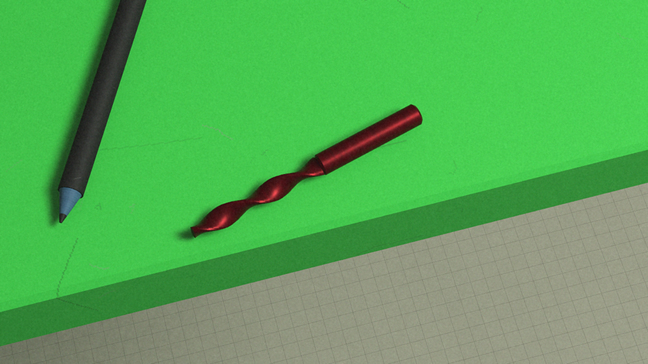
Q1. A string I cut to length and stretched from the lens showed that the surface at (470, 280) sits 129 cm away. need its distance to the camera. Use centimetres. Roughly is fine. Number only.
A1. 129

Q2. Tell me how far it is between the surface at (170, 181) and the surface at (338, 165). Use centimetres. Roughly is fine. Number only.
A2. 5

